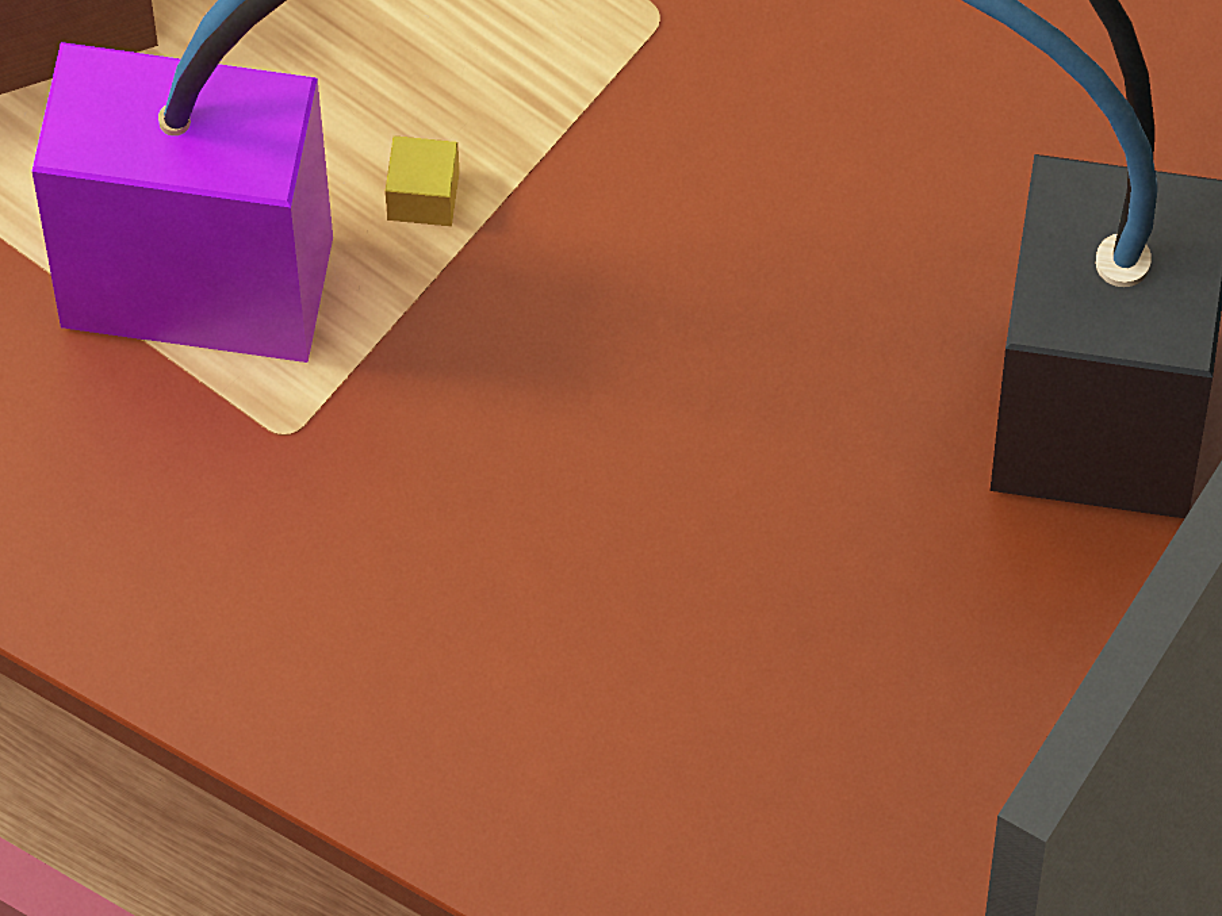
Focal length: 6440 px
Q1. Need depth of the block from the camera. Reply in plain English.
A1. Close to 2.92 meters.

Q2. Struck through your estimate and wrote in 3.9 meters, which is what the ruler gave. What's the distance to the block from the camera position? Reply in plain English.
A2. The camera is 3.9 meters from the block.

